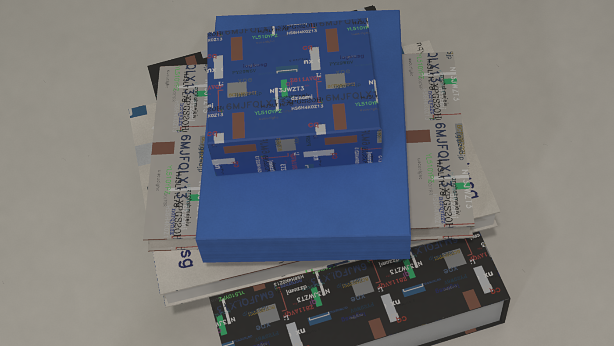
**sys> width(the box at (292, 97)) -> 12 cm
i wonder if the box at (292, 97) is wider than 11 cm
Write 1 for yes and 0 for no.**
1

